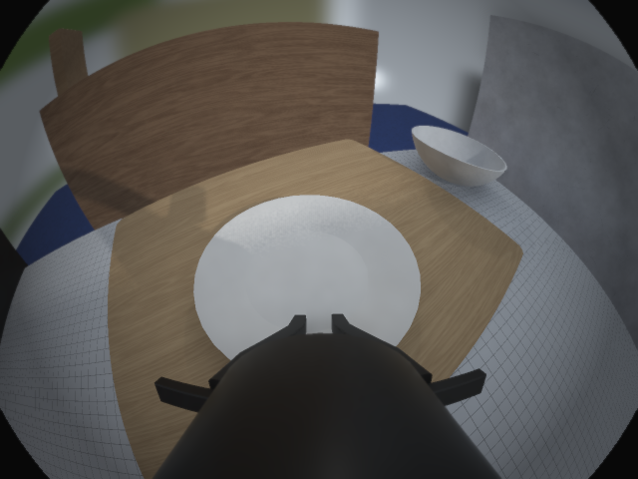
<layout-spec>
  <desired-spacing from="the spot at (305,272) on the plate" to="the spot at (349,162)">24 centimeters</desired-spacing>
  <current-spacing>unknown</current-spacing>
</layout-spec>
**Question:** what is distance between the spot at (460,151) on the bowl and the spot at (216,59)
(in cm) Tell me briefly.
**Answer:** Somewhere around 57 centimeters.

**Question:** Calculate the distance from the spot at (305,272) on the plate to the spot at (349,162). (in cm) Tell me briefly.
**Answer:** Around 22 centimeters, point to point.

